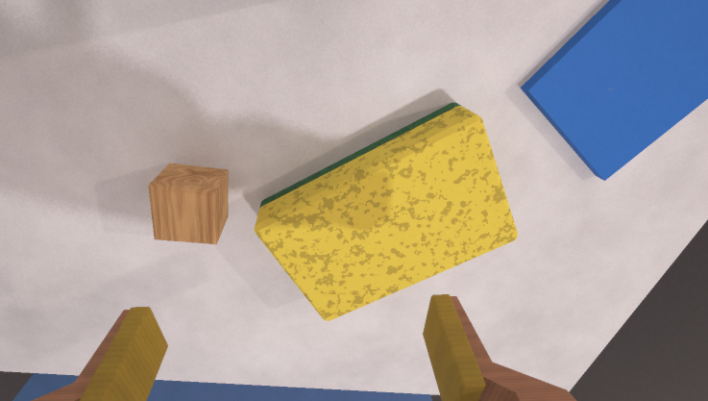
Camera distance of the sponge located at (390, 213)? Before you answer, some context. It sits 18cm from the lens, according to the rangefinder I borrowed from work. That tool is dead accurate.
18cm

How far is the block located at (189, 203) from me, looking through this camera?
~16.3cm

